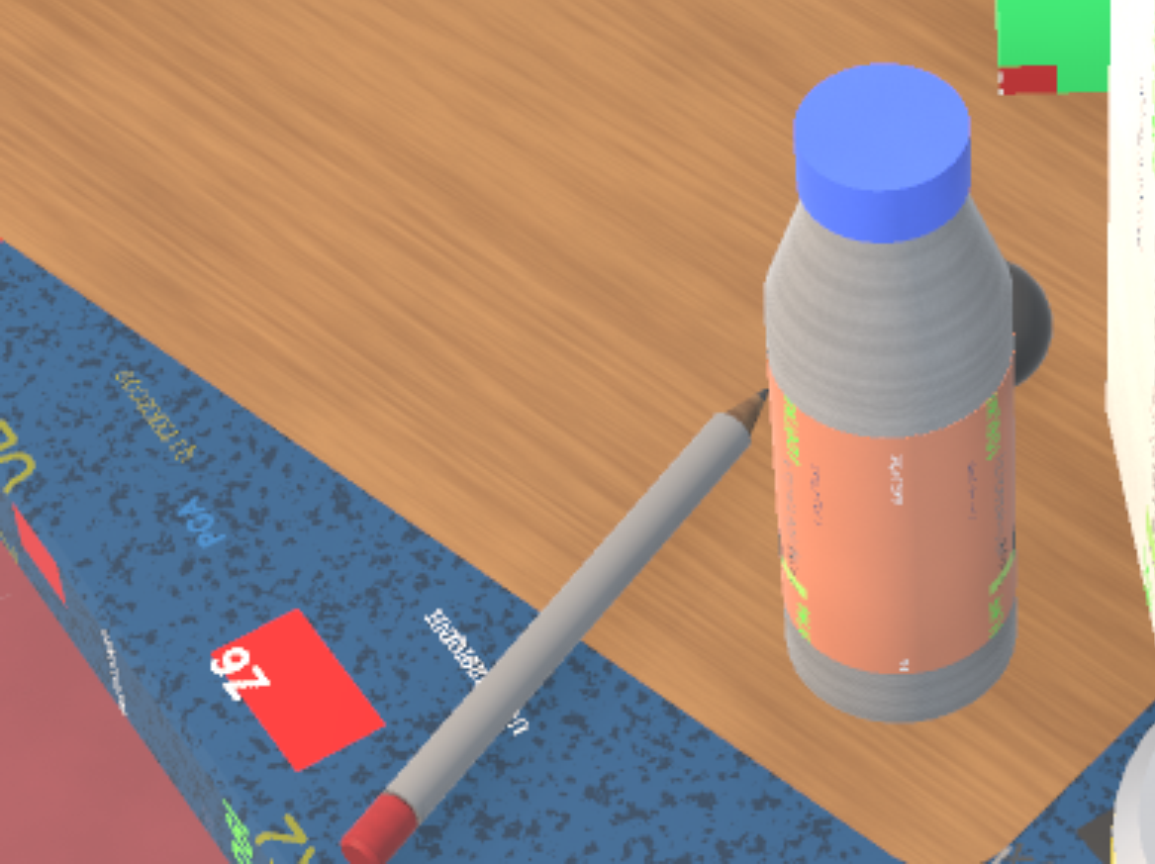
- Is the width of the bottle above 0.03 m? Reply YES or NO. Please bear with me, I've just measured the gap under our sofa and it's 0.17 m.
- YES
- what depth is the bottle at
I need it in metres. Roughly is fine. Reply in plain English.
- The bottle has a depth from the camera of 0.86 m.
